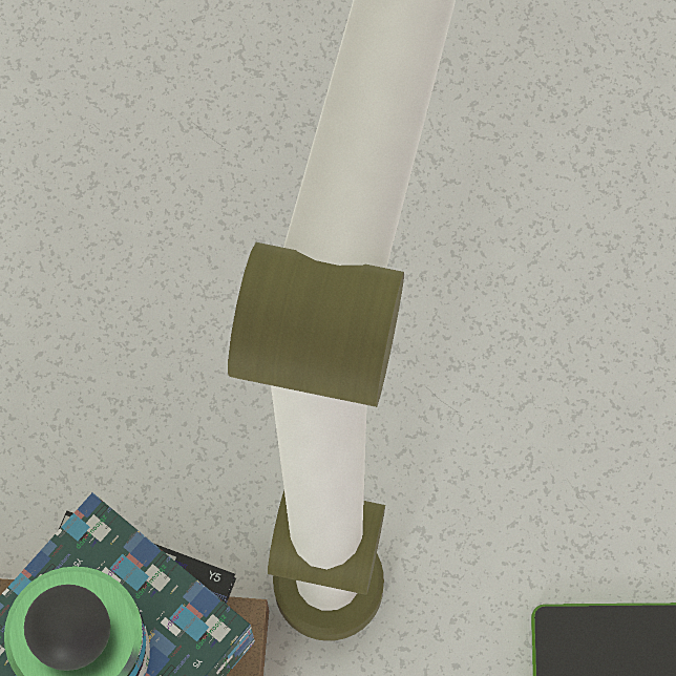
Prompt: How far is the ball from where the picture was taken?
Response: around 1.23 m

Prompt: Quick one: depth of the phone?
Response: around 1.47 m

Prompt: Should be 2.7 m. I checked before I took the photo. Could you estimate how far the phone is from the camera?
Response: 2.7 m

